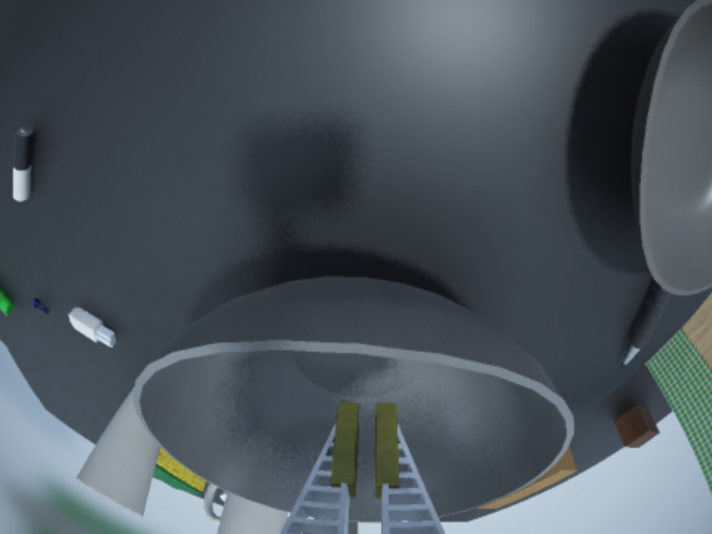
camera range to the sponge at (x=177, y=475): 31.4 cm
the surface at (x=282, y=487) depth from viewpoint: 17.2 cm
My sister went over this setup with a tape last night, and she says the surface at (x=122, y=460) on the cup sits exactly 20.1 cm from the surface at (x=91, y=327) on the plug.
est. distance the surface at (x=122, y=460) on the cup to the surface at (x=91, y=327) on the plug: 20.1 cm
